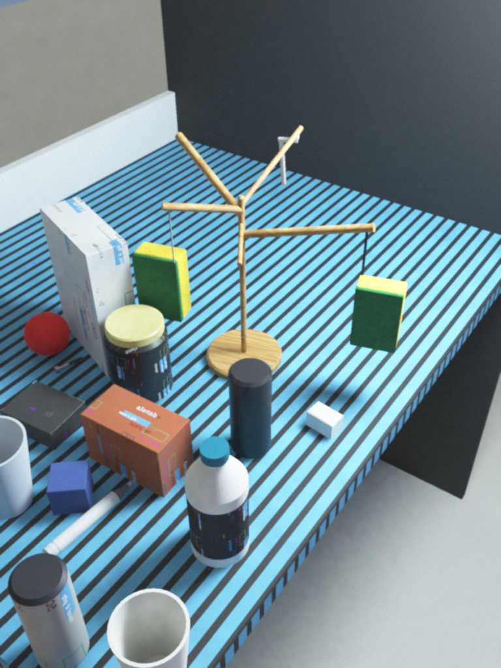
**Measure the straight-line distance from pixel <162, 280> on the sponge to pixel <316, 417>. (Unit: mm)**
Around 275 mm.

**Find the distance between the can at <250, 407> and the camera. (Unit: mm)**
The depth is 843 mm.

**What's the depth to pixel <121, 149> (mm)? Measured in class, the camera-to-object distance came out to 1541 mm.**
1541 mm, going by the figure you gave.

